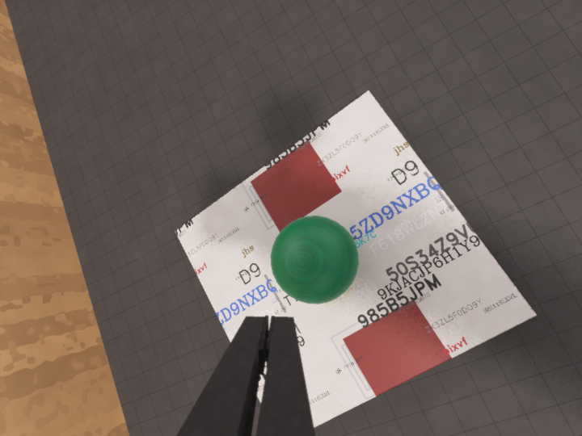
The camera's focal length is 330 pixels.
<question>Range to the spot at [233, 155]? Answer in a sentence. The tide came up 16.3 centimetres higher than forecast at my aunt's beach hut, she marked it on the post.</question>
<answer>It's about 35 centimetres away.</answer>
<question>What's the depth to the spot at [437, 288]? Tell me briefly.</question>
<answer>Estimated at 25.9 centimetres.</answer>
